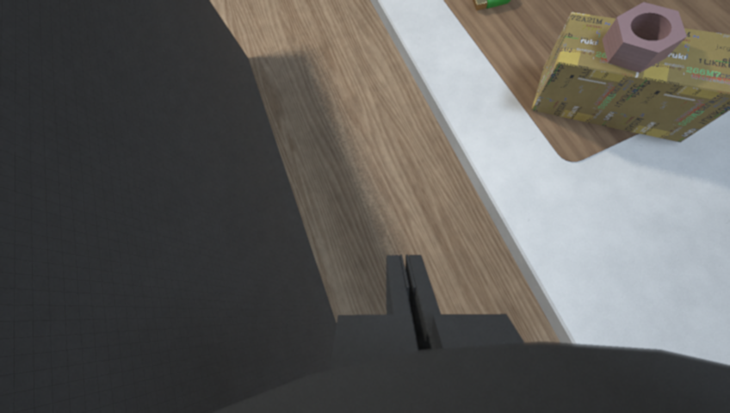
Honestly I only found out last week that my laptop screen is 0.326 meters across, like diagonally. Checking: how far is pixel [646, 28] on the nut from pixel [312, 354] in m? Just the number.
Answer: 0.74
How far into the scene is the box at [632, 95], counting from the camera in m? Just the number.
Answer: 0.256
